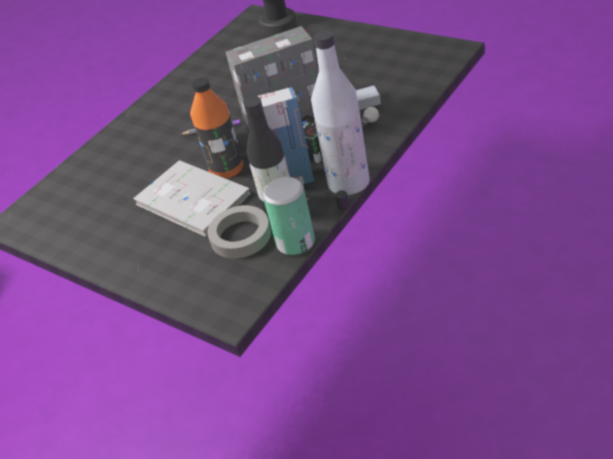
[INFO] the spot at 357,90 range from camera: 1.6 m.
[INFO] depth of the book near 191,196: 1.5 m.
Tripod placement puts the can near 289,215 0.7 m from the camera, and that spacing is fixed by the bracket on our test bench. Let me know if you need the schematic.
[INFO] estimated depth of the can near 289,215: 0.7 m.
